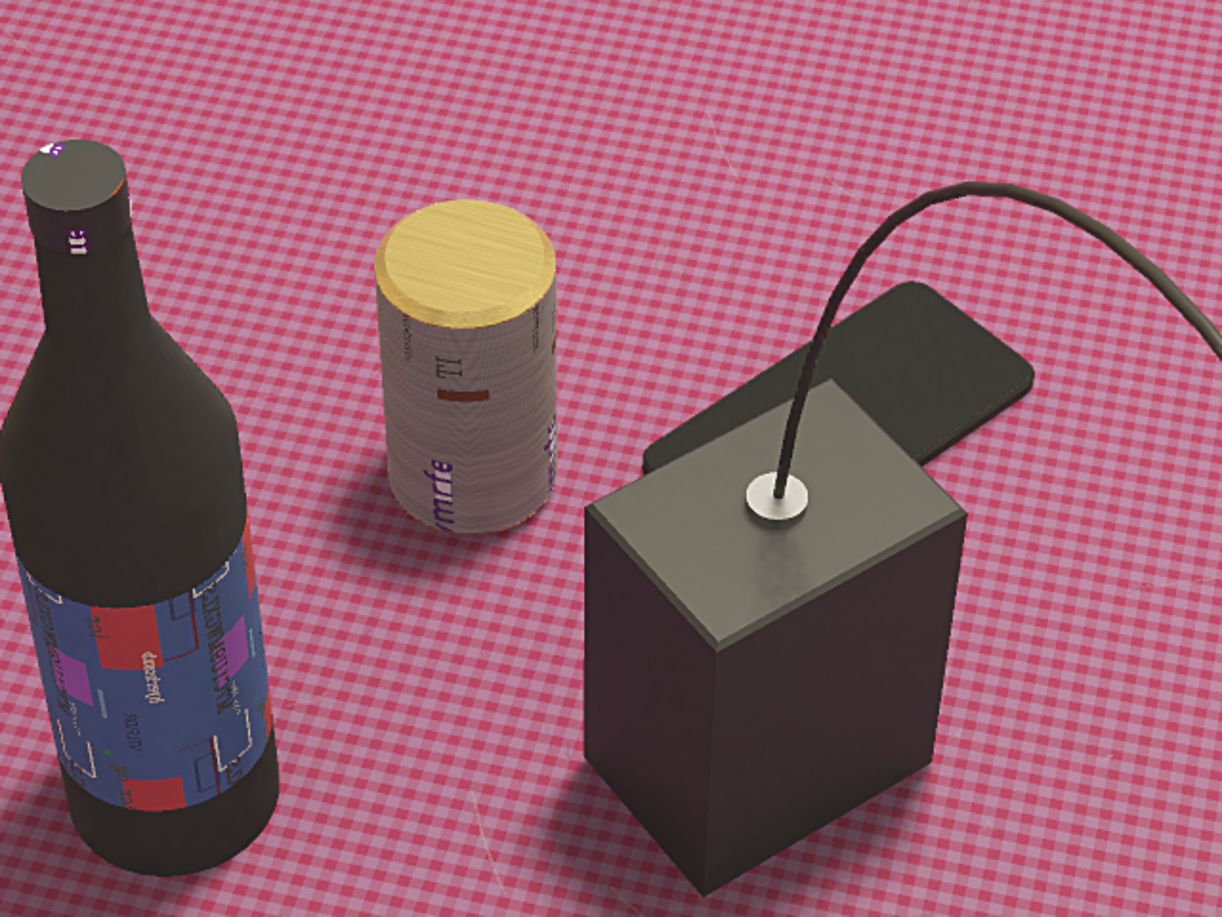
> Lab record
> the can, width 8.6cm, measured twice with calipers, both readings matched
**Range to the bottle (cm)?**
About 128.4cm.

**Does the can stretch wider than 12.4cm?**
Nope.

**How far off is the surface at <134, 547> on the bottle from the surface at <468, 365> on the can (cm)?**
About 26.6cm.

